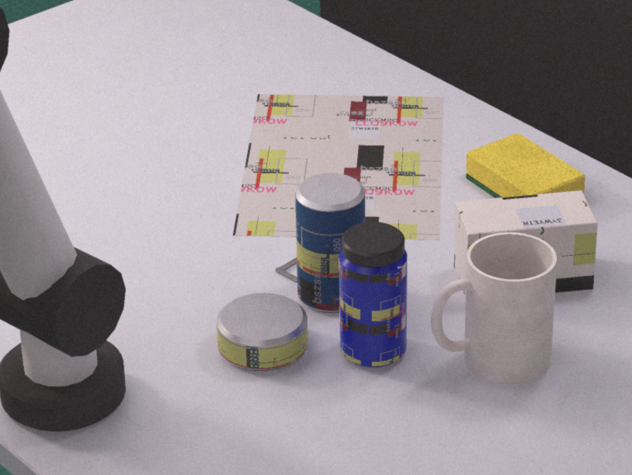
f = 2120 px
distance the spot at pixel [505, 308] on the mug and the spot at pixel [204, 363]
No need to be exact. 0.3 m.
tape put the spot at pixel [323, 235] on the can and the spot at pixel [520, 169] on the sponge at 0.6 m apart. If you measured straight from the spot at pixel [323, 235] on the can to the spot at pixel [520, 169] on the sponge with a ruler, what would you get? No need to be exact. 0.6 m.
